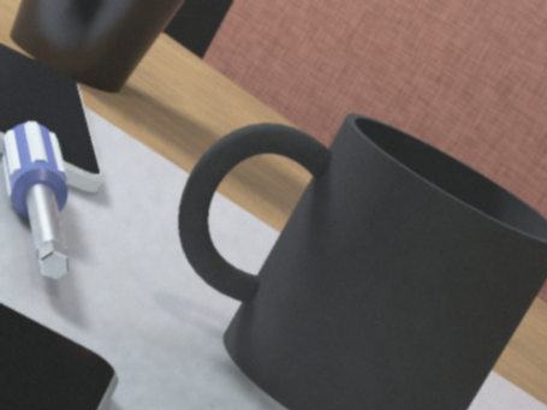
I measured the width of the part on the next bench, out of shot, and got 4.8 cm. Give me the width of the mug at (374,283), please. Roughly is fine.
My estimate is 12 cm.
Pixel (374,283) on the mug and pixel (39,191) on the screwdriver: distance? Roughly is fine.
About 12 cm apart.
